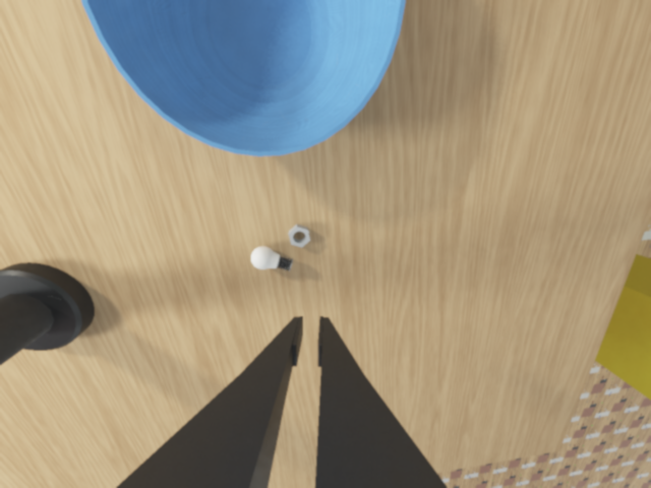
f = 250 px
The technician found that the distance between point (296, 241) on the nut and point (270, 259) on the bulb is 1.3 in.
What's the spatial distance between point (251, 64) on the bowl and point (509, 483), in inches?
115.2 in
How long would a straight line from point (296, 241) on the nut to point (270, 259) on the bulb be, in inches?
1.3 in
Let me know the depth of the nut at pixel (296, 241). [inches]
10.4 in
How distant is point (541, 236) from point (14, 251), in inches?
22.1 in
